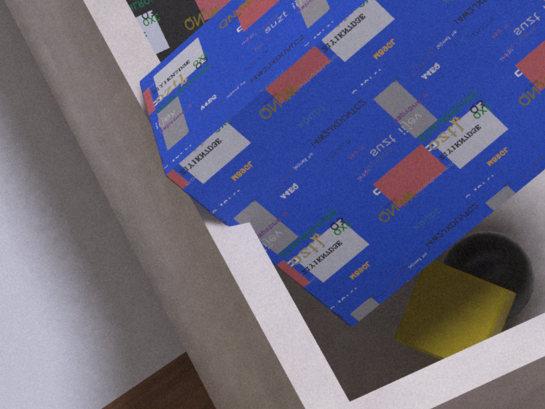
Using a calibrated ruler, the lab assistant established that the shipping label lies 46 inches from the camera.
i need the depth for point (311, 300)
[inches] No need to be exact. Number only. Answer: 34
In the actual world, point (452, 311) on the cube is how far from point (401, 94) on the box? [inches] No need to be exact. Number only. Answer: 6
